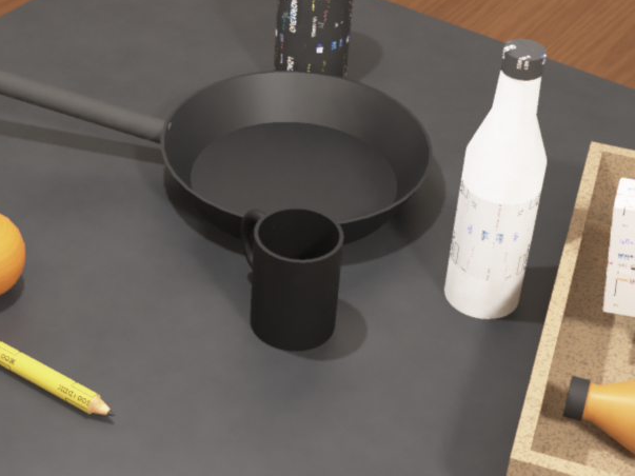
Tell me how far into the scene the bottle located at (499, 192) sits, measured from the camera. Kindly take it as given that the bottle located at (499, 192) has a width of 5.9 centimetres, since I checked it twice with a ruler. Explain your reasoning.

Actual span ~ 5.9 cm (given)
Opposite edges: (463, 171), (542, 186)
Apparent span = sqrt((542 - 463)**2 + (186 - 171)**2) = 80 px
Focal length ~ 1350 px
Distance from the camera = focal length * actual span / apparent span = 1350 * 5.9 / 80 = 99.6 cm
